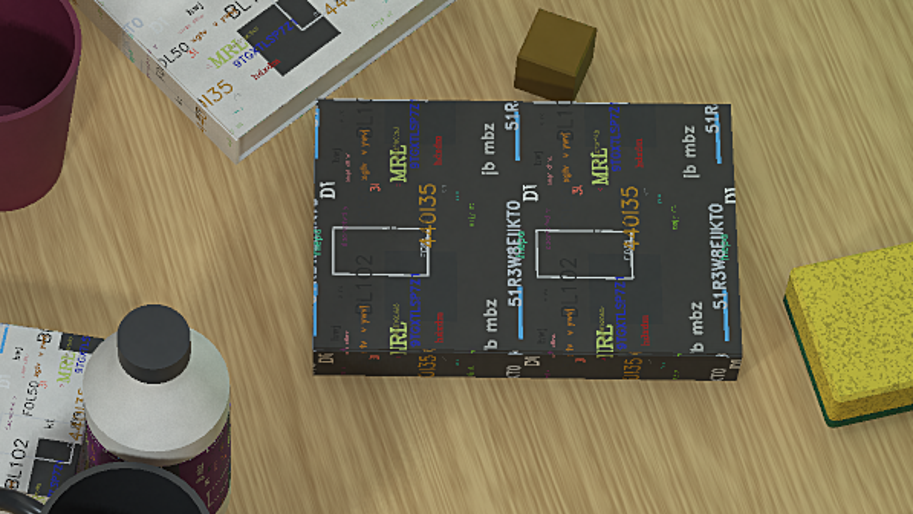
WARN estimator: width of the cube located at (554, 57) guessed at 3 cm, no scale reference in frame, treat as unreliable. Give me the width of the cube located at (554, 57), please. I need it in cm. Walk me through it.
Distance ≈ 175.1 cm
Endpoints: (522, 46), (587, 69)
Size in pixels = √((587 − 522)² + (69 − 46)²) = 69 px
Focal length ≈ 3830 px
Actual size = distance × size in pixels ÷ focal length = 175.1 × 69 ÷ 3830 = 3.2 cm
